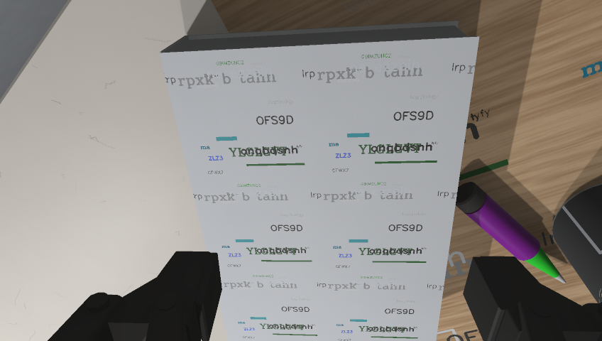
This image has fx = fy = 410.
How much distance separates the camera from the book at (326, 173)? 199 millimeters
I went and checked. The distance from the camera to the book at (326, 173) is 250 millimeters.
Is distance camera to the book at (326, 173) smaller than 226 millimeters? no
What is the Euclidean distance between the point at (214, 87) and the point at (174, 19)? 63 millimeters
